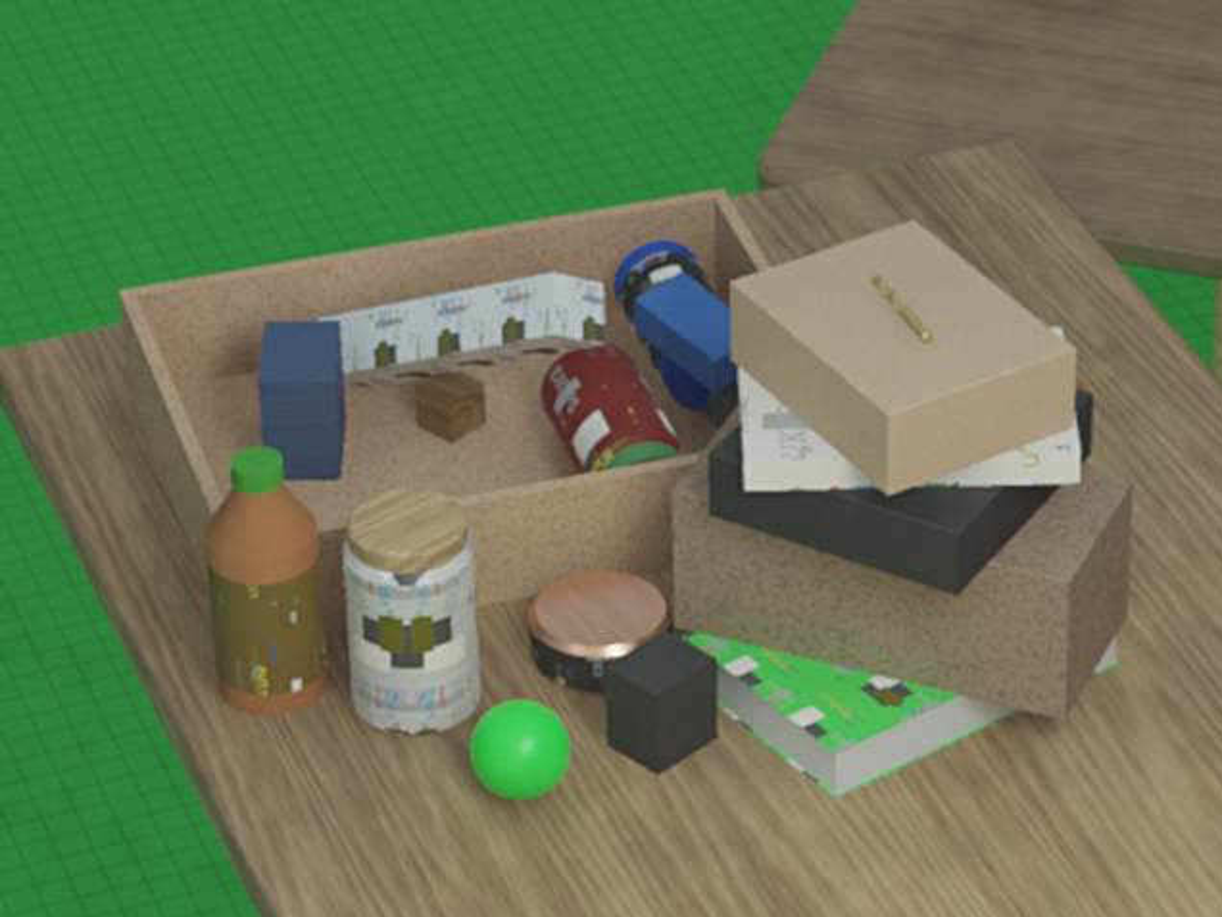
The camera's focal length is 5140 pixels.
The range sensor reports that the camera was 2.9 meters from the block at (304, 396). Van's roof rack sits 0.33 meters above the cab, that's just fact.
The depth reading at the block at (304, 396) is 2.9 meters.
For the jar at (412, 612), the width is 0.07 meters.
